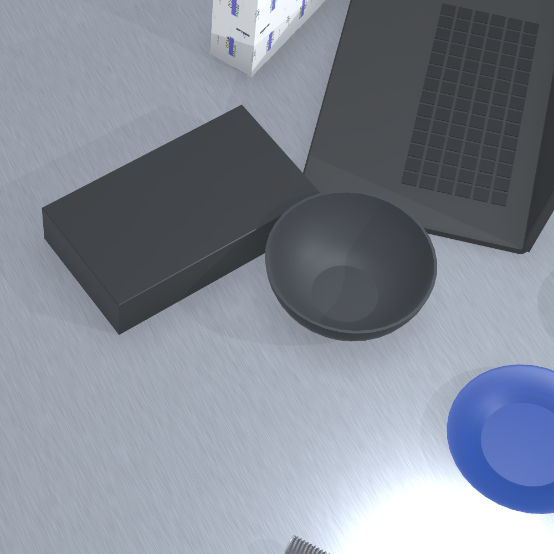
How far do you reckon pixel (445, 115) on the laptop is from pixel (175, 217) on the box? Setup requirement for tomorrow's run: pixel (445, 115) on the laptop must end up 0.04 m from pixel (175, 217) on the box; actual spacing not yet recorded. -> 0.34 m
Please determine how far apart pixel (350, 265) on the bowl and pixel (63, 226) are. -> 0.29 m
